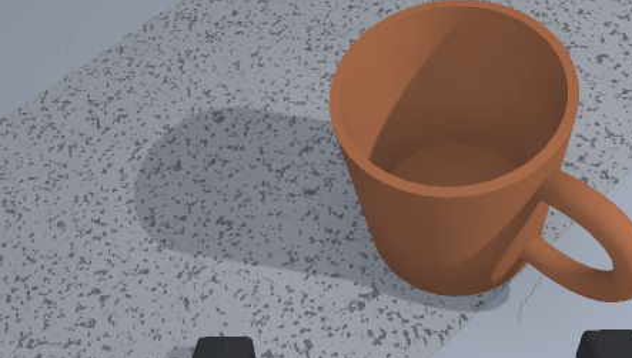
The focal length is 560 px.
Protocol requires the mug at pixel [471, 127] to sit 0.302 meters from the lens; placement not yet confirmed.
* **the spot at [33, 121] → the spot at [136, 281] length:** 0.117 meters
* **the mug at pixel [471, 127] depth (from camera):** 0.222 meters
